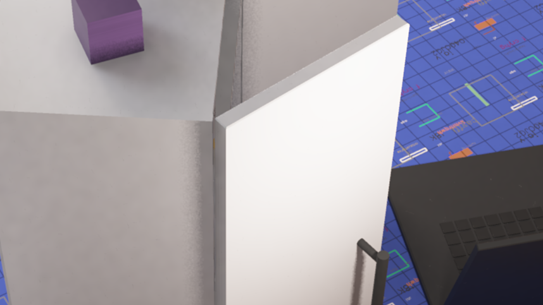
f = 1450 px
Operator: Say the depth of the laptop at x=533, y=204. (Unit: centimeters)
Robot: The camera is 179.7 centimeters from the laptop at x=533, y=204.
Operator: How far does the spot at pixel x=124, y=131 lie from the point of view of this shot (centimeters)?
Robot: I'd say 107.4 centimeters.
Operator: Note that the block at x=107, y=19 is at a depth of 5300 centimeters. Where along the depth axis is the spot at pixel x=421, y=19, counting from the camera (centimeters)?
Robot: I'd say 204.1 centimeters.
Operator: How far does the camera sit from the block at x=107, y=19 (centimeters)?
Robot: I think there's been a mix-up: it looks like 107.4 centimeters, not 5300 centimeters.
